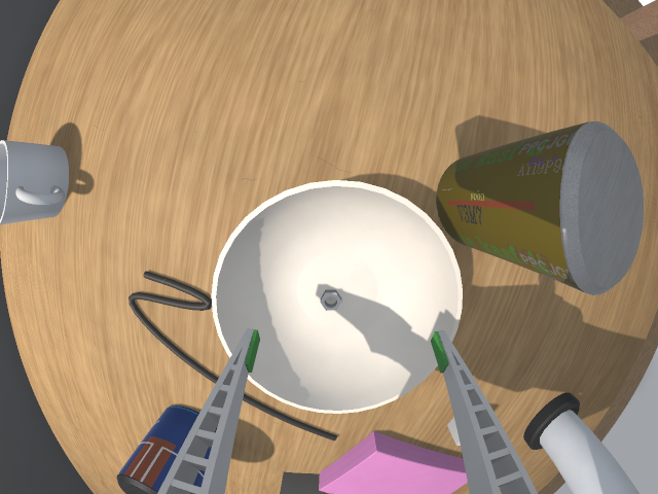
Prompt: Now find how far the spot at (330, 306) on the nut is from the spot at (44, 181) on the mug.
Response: 29.4 cm

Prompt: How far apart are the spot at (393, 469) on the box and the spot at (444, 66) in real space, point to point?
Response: 35.7 cm

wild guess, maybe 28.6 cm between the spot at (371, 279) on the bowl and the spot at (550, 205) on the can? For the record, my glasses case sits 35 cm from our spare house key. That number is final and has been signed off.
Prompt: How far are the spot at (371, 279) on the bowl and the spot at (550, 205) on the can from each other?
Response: 12.9 cm

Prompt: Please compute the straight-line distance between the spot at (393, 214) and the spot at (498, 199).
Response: 6.2 cm

